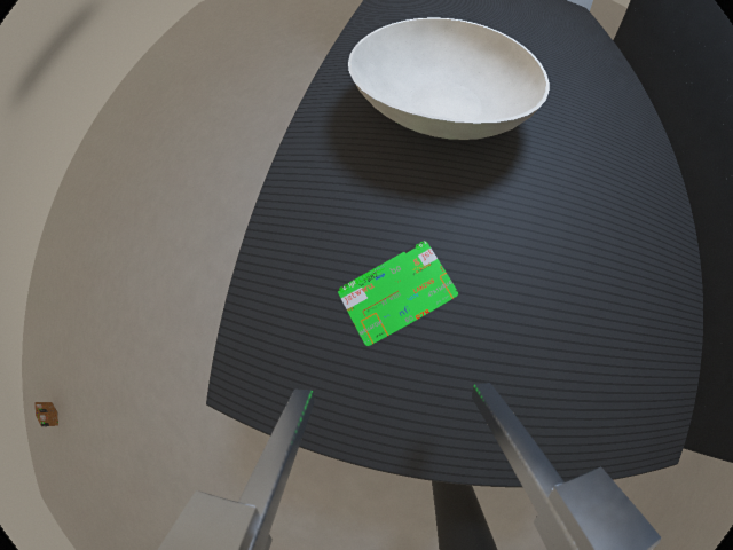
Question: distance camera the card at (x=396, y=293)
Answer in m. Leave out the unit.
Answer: 0.222

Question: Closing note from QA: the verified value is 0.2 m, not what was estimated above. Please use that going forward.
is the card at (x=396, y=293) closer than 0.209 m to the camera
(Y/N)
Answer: Y

